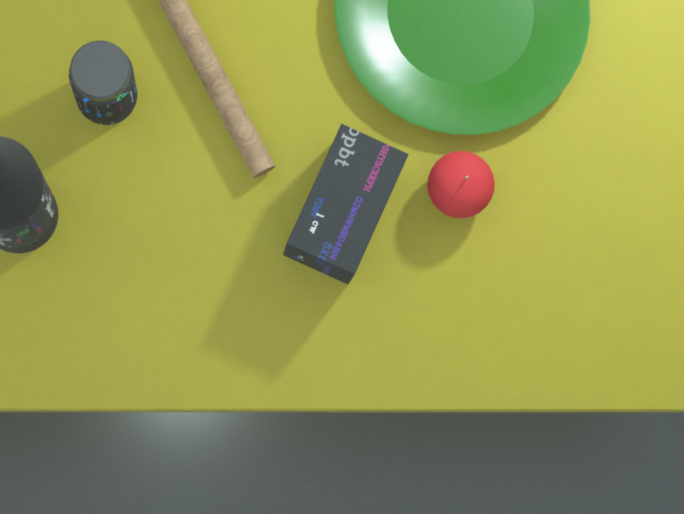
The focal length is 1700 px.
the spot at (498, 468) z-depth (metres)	2.38
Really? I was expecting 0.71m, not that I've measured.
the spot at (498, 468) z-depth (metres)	2.38
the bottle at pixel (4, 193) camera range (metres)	1.43
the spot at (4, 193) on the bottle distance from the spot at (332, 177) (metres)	0.33
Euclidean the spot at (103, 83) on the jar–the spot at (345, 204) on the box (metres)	0.25
